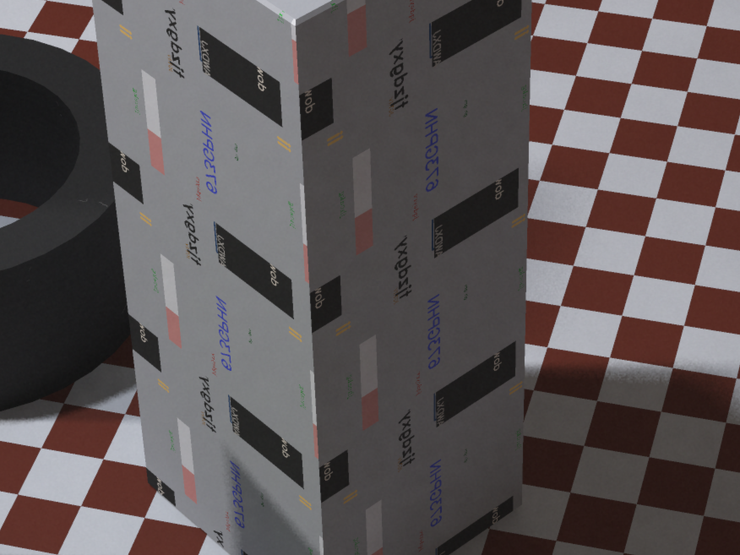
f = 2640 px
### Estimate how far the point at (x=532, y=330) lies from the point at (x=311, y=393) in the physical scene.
14.7 centimeters.

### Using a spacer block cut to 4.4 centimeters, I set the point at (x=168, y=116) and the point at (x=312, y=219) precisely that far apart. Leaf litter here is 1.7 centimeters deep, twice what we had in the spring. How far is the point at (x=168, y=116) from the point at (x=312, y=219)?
4.4 centimeters.

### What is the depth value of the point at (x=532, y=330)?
68.5 centimeters.

